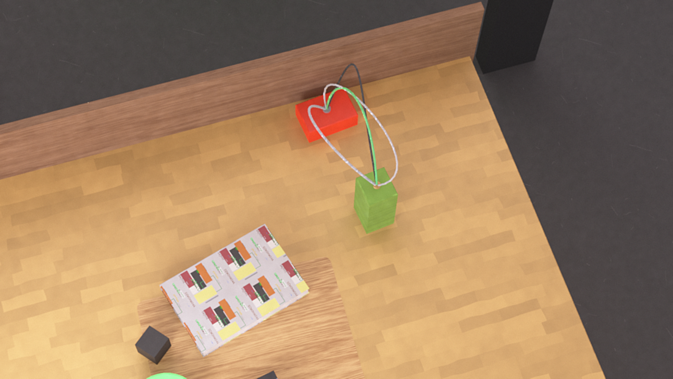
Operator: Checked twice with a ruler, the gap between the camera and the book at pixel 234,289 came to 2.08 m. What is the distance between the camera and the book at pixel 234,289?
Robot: 2.08 m.
